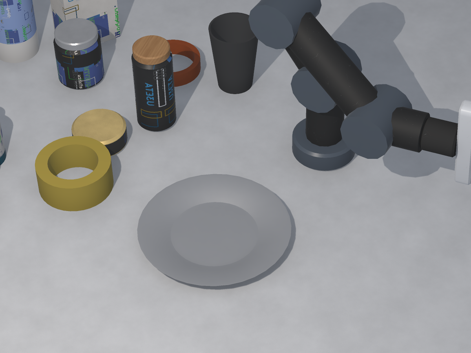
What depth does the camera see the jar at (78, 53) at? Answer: Approx. 2.12m
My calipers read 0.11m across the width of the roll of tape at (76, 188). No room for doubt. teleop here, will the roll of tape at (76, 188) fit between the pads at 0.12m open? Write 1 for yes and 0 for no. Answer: 1
